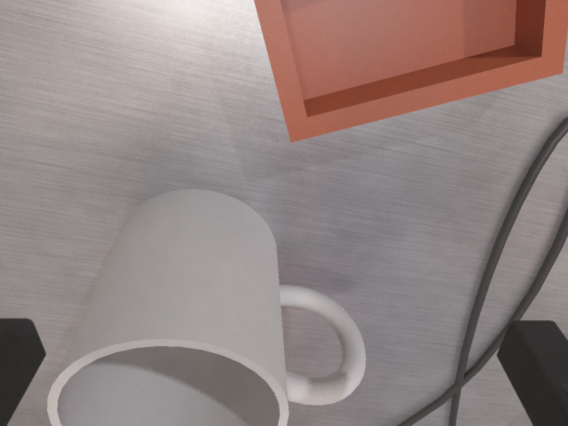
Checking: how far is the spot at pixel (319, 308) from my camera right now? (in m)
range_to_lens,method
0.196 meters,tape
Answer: 0.196
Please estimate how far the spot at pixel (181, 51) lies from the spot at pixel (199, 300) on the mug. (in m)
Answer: 0.09
